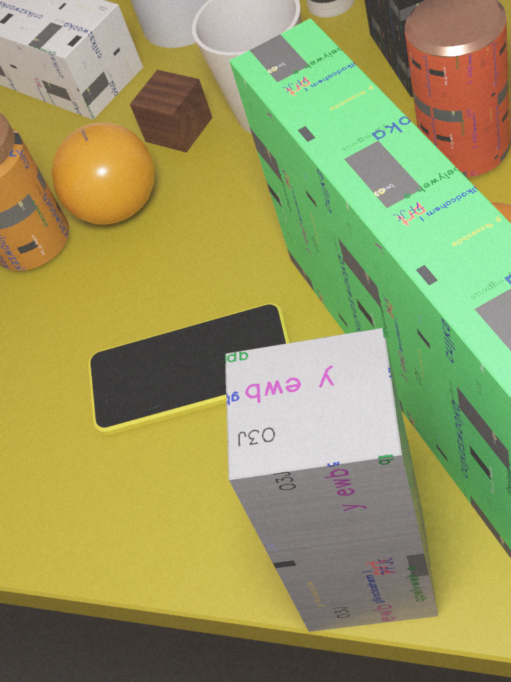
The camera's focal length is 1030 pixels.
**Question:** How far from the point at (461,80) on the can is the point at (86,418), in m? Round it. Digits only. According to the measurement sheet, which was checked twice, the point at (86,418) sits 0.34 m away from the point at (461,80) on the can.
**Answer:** 0.34

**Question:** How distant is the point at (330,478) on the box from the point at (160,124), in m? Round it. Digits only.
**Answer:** 0.46

